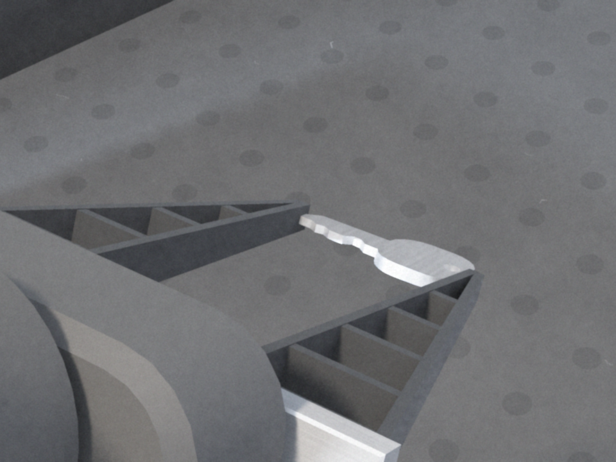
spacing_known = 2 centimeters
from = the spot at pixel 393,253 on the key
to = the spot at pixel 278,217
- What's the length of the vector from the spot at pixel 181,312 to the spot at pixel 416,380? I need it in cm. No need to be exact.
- Roughly 4 centimeters.
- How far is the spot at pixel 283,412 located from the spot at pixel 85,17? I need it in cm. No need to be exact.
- Roughly 53 centimeters.
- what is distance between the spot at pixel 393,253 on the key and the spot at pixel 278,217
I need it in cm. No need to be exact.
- 2 centimeters.
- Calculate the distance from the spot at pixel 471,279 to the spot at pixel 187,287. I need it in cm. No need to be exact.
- Roughly 28 centimeters.
